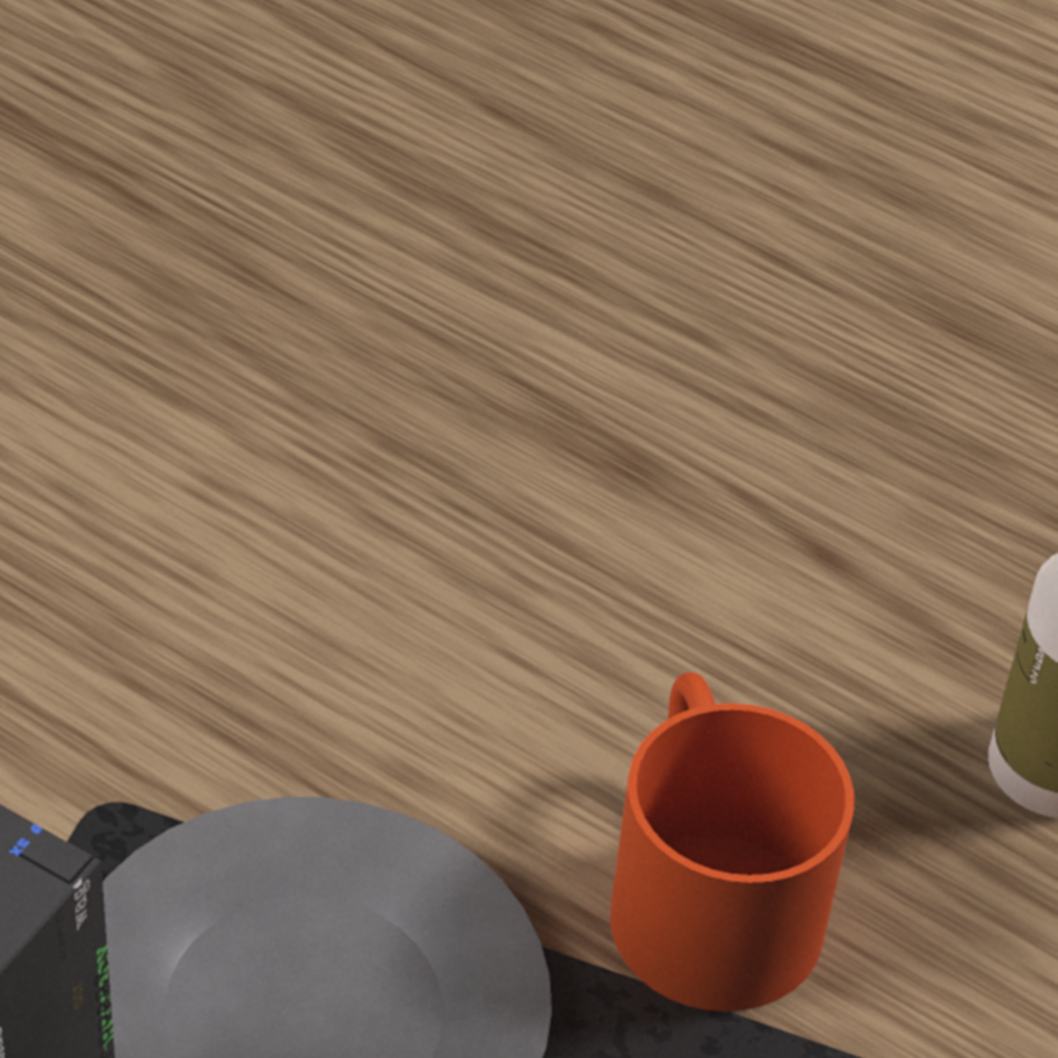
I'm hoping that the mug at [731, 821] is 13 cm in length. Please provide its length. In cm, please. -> 11.2
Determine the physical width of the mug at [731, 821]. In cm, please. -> 7.8
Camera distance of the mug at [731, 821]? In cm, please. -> 120
